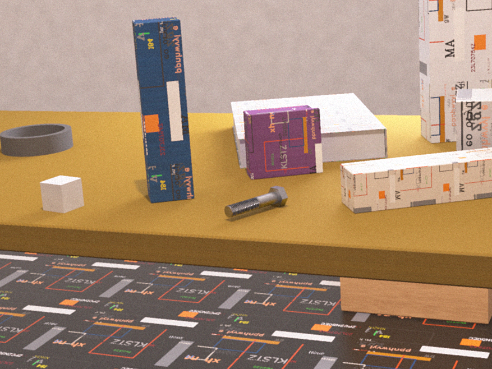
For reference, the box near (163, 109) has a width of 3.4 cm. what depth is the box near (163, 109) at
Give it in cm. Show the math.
Actual span = 3.4 cm (from the question)
Endpoints: (140, 112), (187, 107)
Span in pixels = √((187 - 140)² + (112 - 107)²) = 47 px
Focal length ≈ 1010 px
Distance = focal length × actual span / span in pixels = 1010 × 3.4 / 47 = 73.1 cm
